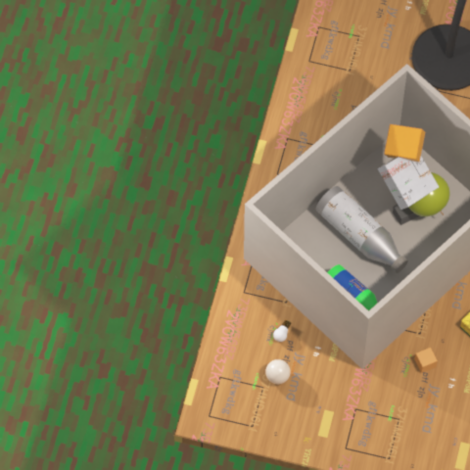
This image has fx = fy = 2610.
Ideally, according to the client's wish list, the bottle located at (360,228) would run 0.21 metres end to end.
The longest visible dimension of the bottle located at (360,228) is 0.2 metres.
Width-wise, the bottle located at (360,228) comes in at 0.06 metres.
